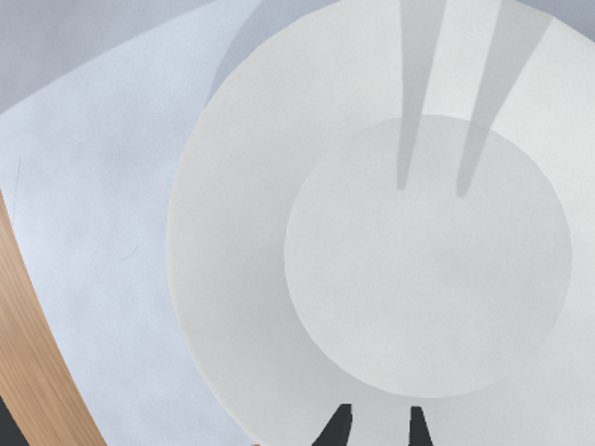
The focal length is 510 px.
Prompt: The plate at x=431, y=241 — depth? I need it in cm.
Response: 15.3cm

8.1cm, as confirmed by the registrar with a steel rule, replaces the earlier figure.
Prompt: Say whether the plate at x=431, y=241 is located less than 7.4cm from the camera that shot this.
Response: Nope

